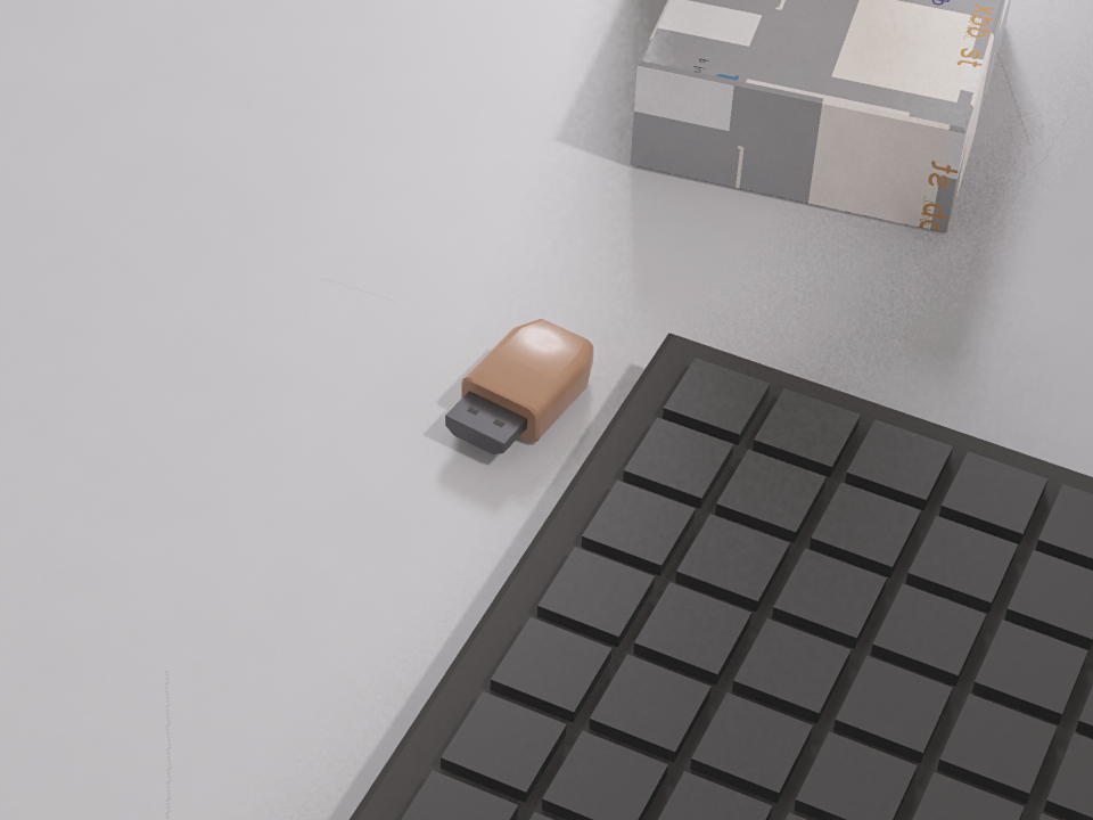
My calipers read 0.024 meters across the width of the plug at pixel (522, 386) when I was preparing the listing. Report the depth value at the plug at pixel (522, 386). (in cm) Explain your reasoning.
Real size ≈ 2.4 cm (your figure)
Endpoints: (487, 355), (555, 420)
Size in pixels = √((555 - 487)² + (420 - 355)²) = 94 px
Focal length ≈ 2430 px
Depth = focal length · real size / size in pixels = 2430 · 2.4 / 94 = 62.0 cm
